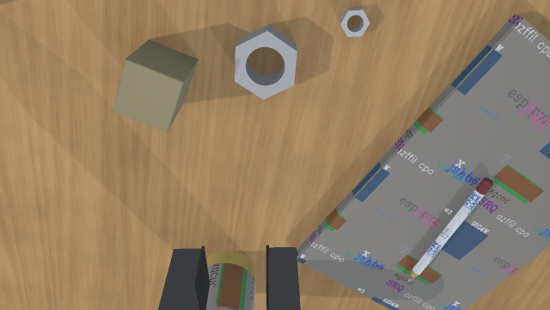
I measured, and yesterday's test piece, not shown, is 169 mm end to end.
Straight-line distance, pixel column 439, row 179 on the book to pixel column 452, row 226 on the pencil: 43 mm.
